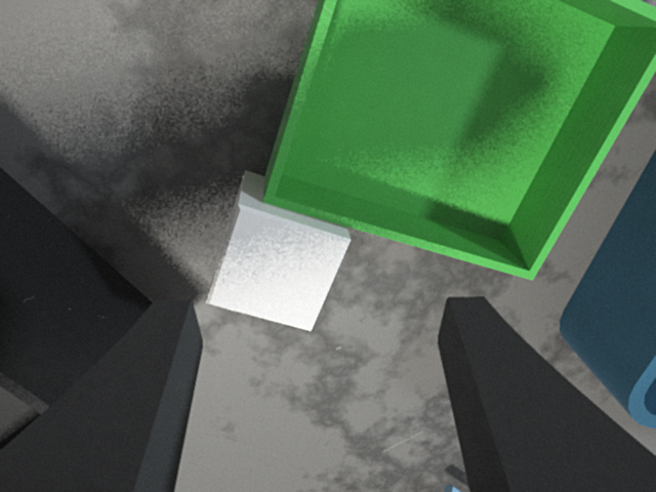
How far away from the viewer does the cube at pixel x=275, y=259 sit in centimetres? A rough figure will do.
16
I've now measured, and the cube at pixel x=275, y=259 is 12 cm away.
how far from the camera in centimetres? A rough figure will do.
12
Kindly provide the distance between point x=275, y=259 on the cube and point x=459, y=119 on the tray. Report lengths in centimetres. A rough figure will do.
7
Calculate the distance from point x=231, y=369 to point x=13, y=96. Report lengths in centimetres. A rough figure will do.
10
